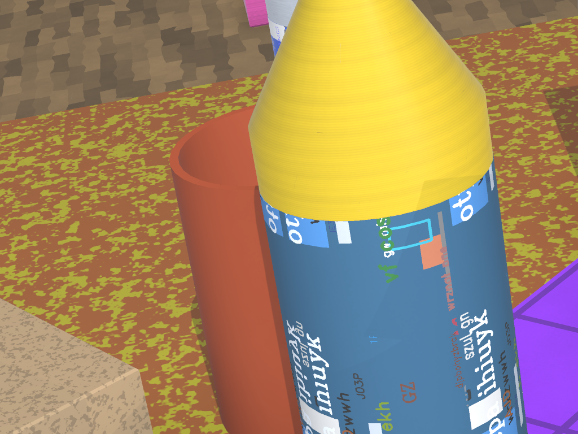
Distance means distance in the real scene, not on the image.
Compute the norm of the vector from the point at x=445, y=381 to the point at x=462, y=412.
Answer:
Close to 13 millimetres.
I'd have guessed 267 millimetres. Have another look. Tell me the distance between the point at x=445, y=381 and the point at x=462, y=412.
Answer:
They're about 13 millimetres apart.
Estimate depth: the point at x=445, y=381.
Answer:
Looks like 544 millimetres.
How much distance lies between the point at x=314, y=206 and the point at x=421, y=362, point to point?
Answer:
Roughly 56 millimetres.
